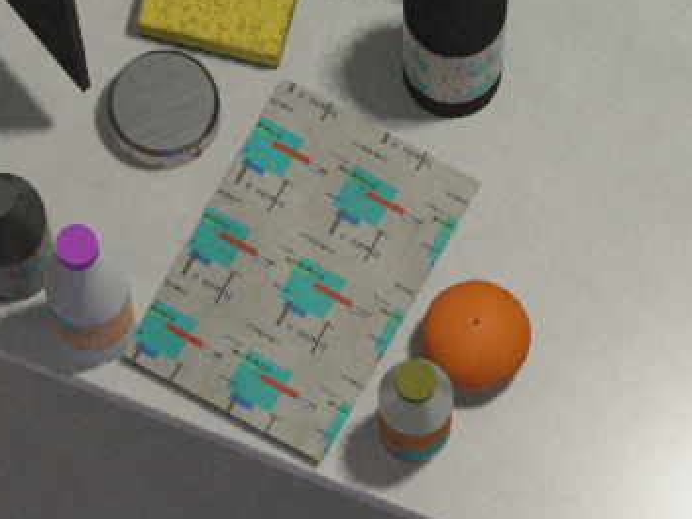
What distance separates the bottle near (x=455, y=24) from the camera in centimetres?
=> 340 cm.
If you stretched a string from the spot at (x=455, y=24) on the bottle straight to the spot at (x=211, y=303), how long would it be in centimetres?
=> 31 cm.
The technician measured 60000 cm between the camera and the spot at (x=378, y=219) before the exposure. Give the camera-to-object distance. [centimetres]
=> About 356 cm, going by the photo. Is 60000 cm a typo?
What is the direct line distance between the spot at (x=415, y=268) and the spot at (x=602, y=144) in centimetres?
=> 18 cm.
